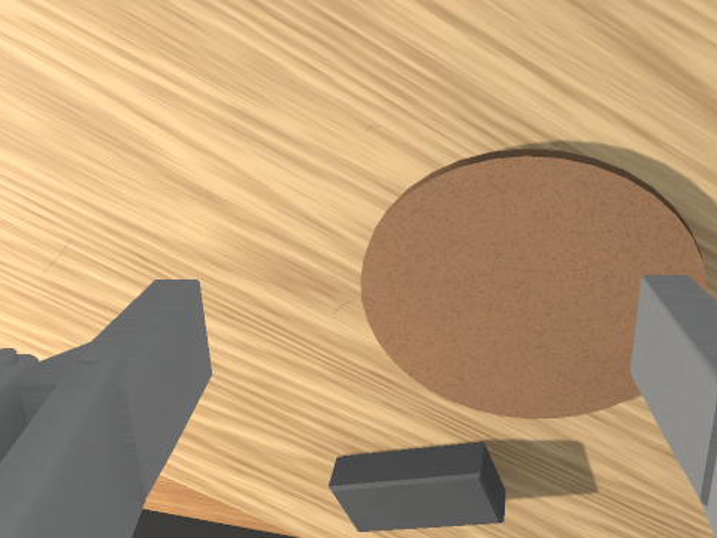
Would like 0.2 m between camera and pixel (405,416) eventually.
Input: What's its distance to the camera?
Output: Approximately 0.255 m
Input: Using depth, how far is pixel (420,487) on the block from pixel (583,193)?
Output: Approximately 0.126 m
